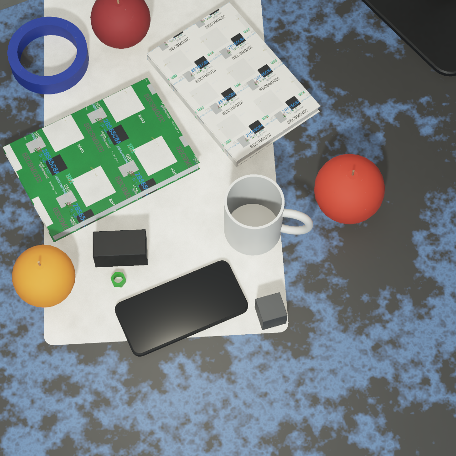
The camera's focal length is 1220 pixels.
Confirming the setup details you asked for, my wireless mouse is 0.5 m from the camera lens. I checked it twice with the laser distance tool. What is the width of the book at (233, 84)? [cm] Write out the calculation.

Distance from the camera: about 154.0 cm
Edge pixels: (193, 115), (271, 50)
Apparent size = sqrt((271 - 193)^2 + (115 - 50)^2) = 102 px
Real size = distance from the camera * apparent size / focal length = 154.0 * 102 / 1220 = 12.9 cm
